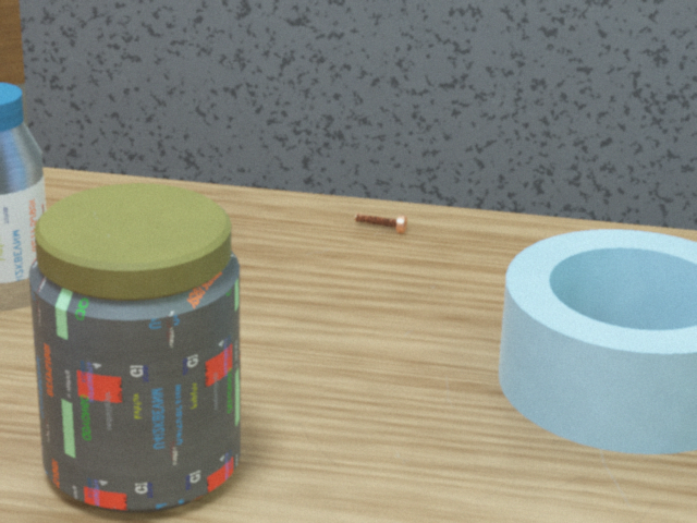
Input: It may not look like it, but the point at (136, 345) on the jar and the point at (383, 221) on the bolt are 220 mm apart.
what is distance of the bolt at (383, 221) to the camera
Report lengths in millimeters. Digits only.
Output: 637
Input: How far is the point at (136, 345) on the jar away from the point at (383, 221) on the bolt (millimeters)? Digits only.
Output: 220
